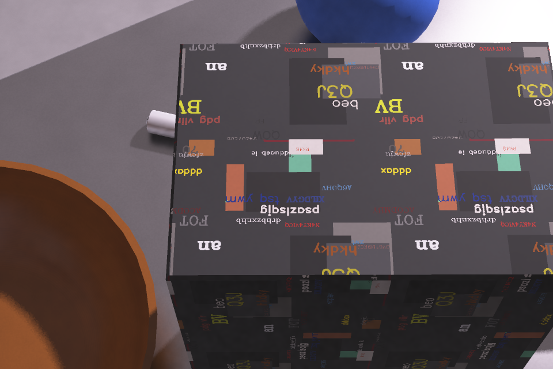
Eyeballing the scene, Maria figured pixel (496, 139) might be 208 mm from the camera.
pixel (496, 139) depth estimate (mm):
232
